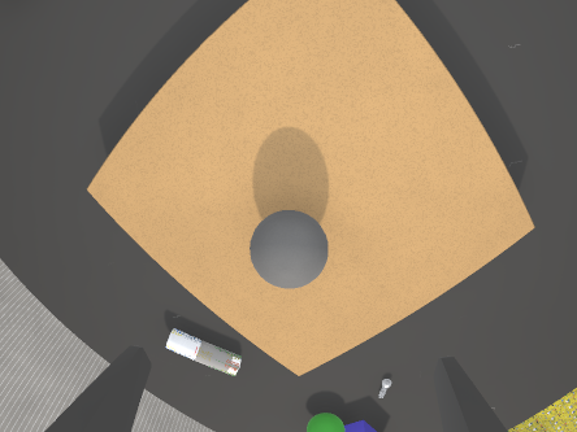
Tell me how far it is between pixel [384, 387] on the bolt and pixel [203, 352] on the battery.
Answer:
About 18.1 centimetres
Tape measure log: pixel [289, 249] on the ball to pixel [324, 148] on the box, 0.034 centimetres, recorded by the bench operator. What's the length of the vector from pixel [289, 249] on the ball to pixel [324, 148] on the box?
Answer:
That 0.034 centimetres doesn't fit this picture. I'd estimate 5.8 centimetres.
